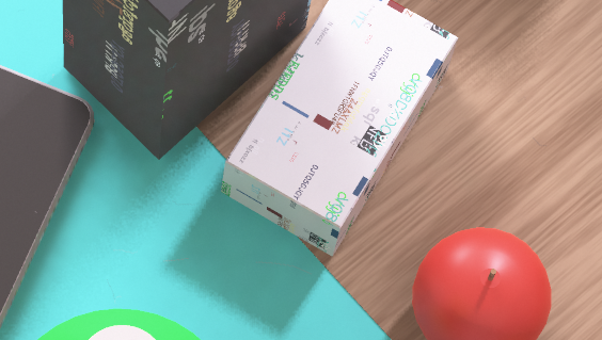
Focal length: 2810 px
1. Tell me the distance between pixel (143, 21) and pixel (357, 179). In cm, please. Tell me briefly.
Roughly 14.5 cm.
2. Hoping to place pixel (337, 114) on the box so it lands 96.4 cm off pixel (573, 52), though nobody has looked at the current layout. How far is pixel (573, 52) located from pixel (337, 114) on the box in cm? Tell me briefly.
My estimate is 13.5 cm.
